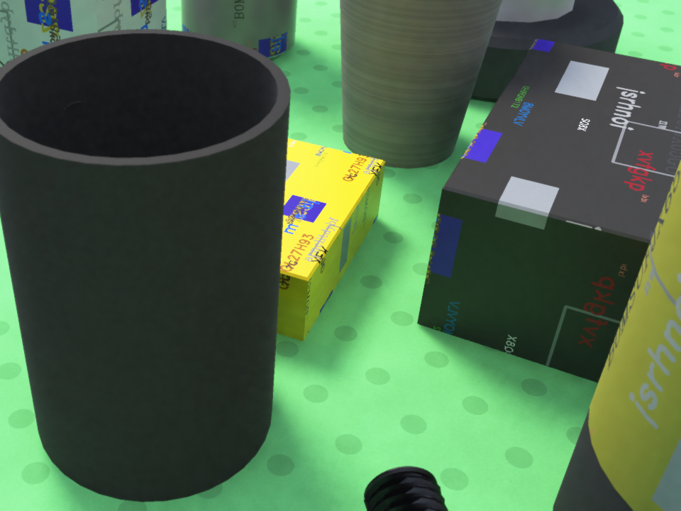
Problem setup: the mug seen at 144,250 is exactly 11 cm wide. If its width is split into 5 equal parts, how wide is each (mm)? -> 22
